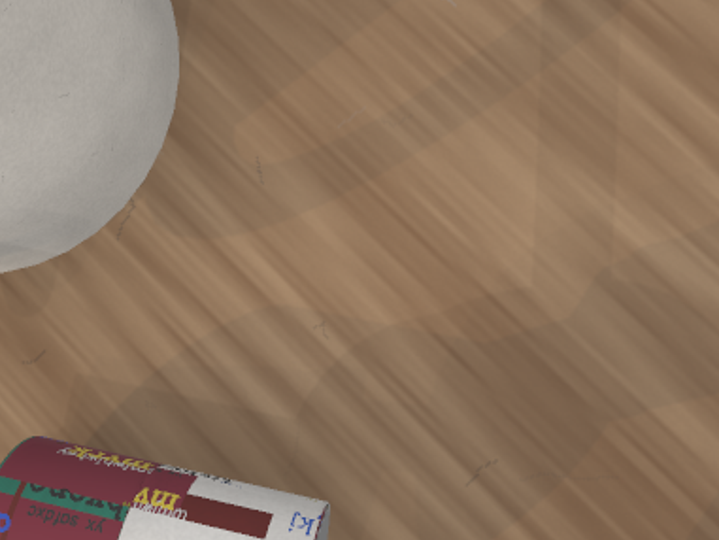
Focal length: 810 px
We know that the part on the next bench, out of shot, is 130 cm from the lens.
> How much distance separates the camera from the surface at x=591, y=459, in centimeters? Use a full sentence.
The surface at x=591, y=459 sits 16.3 centimetres from the camera.
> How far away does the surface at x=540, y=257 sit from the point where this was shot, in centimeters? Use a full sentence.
Along the camera's viewing axis, the surface at x=540, y=257 is 16.8 centimetres out.
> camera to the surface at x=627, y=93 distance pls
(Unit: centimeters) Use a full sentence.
Measured from the camera, the surface at x=627, y=93 is 17 centimetres away.
